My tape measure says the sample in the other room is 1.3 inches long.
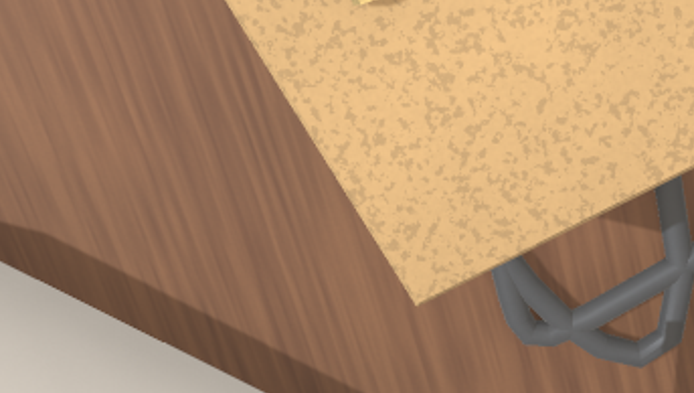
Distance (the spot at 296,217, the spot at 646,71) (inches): 3.8
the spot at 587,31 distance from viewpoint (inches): 4.8
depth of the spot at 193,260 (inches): 8.2
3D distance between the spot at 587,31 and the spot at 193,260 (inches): 4.4
